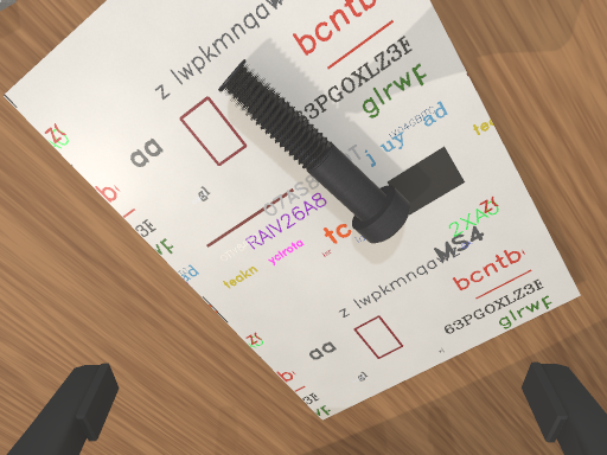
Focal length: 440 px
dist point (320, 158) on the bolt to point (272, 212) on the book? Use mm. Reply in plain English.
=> Approximately 43 mm.
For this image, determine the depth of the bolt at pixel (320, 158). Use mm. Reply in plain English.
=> It's roughly 175 mm from the lens.
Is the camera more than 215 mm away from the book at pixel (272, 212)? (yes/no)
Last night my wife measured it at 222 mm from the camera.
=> Yes.
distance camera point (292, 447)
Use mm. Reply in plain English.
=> The depth is 317 mm.
